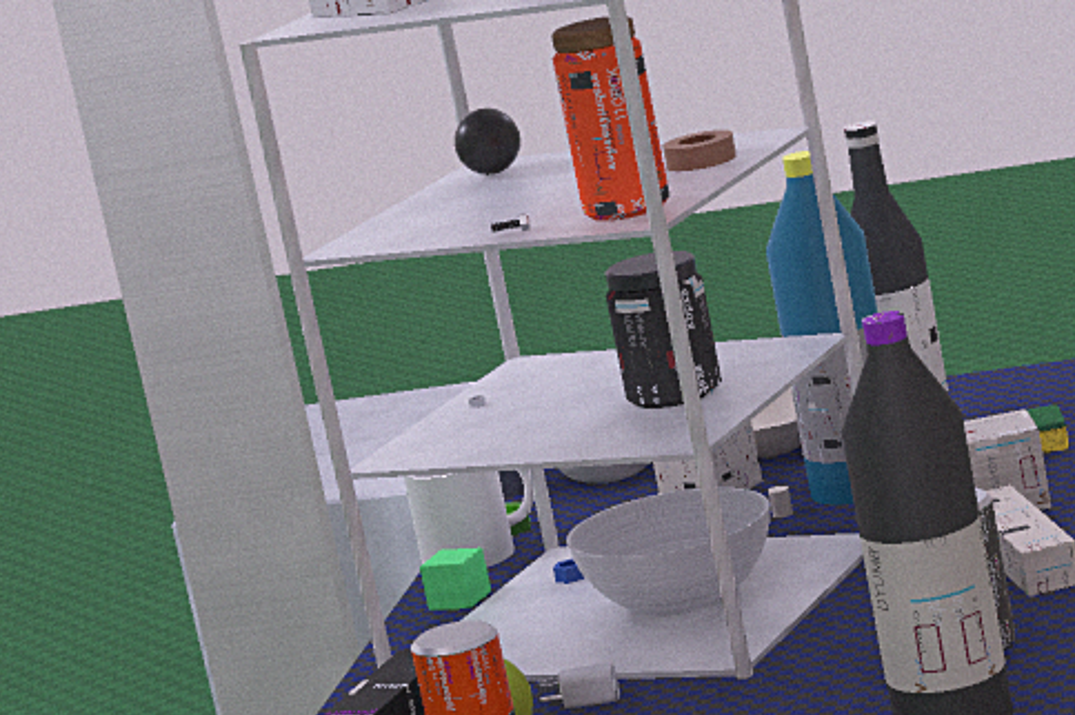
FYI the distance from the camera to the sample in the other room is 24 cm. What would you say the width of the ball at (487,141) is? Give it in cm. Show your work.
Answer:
Depth ≈ 308.7 cm
Edges: (456, 142), (518, 142)
Size in the image = 518 - 456 = 62 px
Focal length ≈ 3650 px
Real size = depth × size in the image / focal length = 308.7 × 62 / 3650 = 5.2 cm
